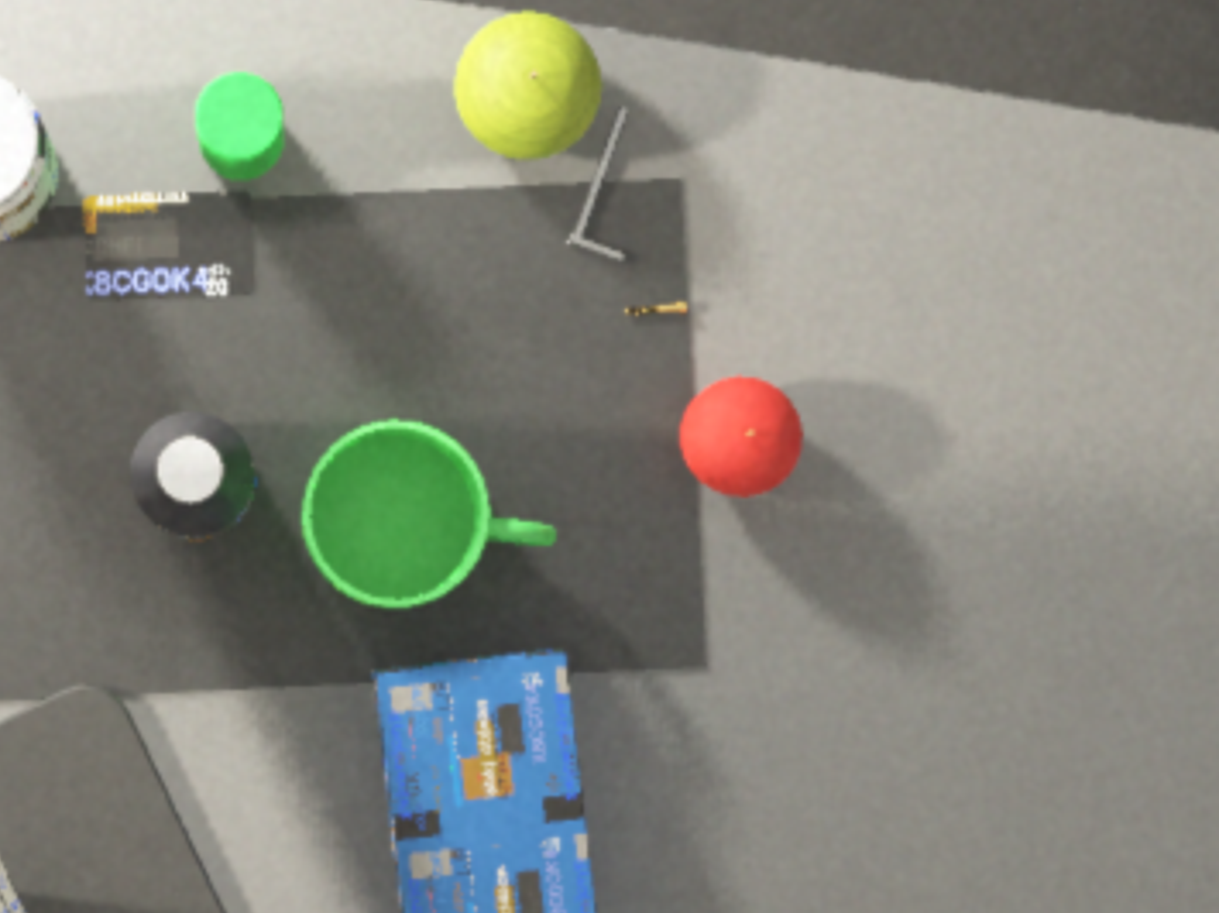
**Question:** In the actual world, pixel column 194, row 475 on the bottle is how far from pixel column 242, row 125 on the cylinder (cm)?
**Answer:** 19 cm

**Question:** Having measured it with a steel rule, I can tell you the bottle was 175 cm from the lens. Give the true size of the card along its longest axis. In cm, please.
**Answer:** 8 cm

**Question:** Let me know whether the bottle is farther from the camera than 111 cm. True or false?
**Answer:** true

